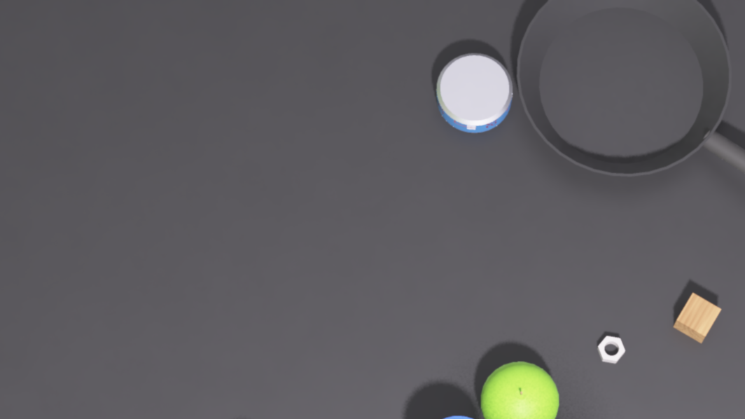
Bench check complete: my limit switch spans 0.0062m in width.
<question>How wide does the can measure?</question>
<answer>0.08m</answer>
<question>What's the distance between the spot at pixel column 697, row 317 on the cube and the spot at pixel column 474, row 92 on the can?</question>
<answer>0.35m</answer>
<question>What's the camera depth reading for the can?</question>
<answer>2.53m</answer>
